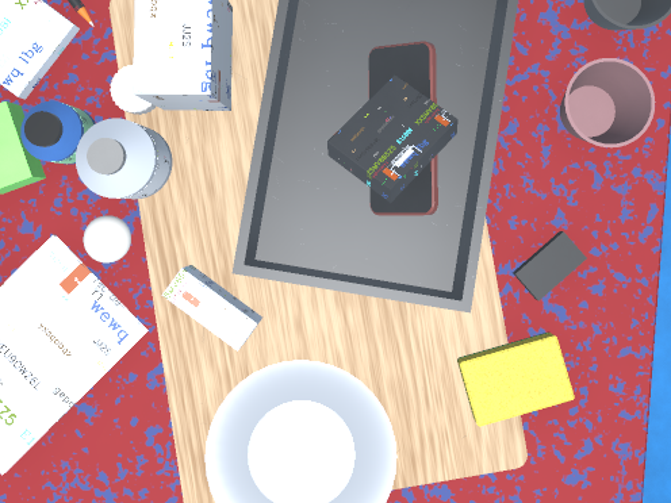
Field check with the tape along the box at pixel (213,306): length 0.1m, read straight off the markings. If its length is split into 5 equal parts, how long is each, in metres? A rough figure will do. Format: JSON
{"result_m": 0.02}
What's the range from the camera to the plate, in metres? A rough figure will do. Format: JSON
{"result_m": 1.47}
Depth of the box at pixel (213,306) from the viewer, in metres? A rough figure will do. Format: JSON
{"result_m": 1.41}
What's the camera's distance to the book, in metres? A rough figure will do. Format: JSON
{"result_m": 1.47}
